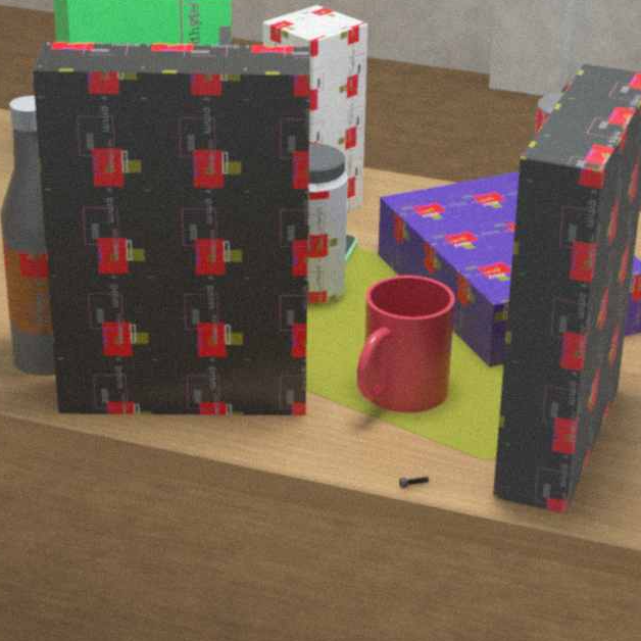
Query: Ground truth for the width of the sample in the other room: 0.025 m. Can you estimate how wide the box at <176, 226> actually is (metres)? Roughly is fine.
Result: 0.2 m
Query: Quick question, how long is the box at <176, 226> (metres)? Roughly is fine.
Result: 0.3 m
